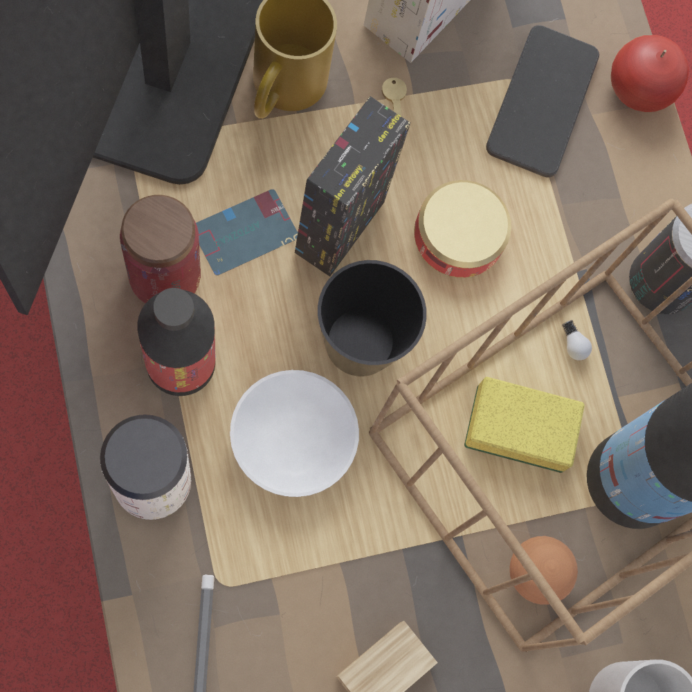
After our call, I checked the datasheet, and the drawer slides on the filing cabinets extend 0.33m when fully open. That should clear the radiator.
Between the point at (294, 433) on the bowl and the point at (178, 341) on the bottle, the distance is 0.169m.
